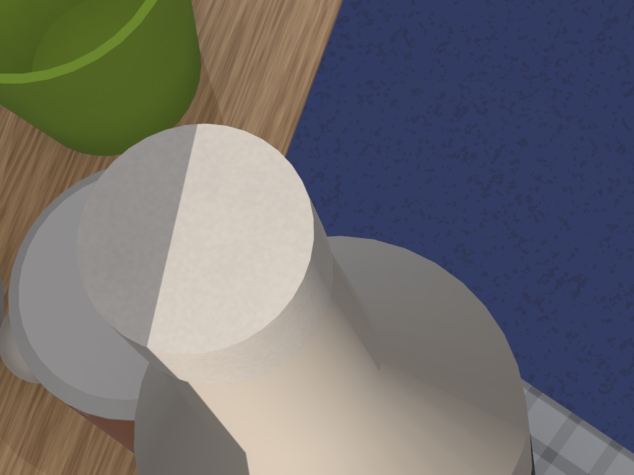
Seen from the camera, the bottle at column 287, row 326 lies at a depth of 19.8 centimeters.
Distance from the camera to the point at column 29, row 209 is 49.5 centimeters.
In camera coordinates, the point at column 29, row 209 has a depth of 49.5 centimeters.
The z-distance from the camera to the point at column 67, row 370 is 35.6 centimeters.
